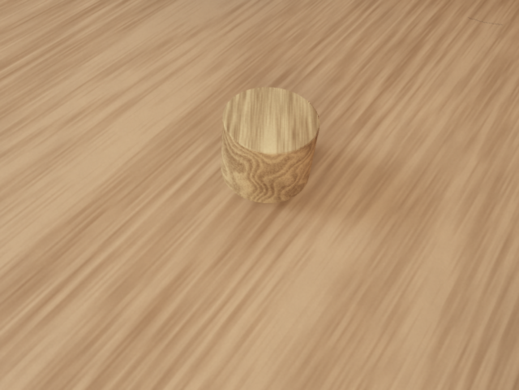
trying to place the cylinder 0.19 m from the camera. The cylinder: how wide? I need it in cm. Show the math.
Distance from the camera ≈ 20.6 cm
Edge pixels: (221, 143), (314, 146)
Size in pixels = √((314 - 221)² + (146 - 143)²) = 93 px
Focal length ≈ 550 px
Real size = distance from the camera × size in pixels / focal length = 20.6 × 93 / 550 = 3.5 cm
